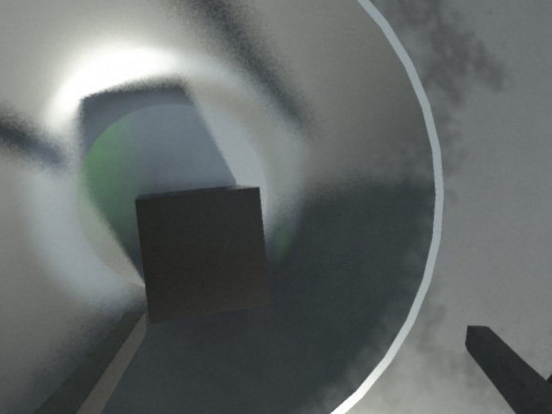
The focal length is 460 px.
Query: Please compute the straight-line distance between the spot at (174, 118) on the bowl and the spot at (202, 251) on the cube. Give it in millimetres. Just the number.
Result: 60
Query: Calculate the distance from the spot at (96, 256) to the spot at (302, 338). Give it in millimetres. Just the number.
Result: 82
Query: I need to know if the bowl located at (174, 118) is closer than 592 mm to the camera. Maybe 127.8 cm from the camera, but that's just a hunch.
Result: yep
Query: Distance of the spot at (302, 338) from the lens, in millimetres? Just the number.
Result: 171
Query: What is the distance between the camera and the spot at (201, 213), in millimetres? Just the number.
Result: 141
